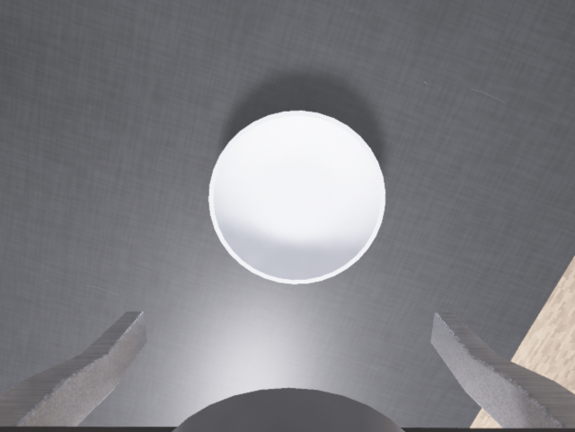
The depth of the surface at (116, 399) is 11.1 in.
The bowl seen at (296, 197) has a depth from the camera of 8.9 in.
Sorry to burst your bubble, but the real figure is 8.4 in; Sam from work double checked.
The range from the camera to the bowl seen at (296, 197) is 8.4 in.
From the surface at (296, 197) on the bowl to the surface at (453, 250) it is 4.9 in.
